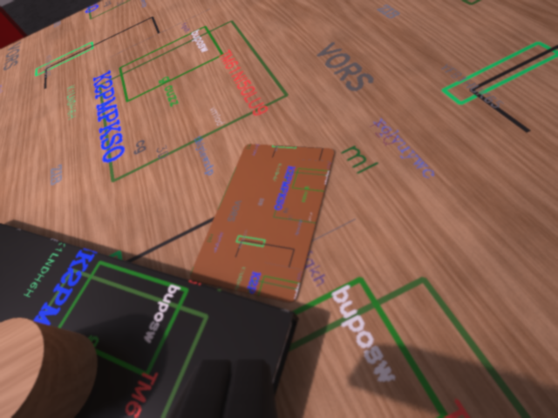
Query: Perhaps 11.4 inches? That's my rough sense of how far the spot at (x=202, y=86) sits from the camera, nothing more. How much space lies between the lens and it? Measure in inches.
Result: Somewhere near 9.4 inches.
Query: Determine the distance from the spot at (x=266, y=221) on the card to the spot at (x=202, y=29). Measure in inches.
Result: About 8.3 inches, straight-line.
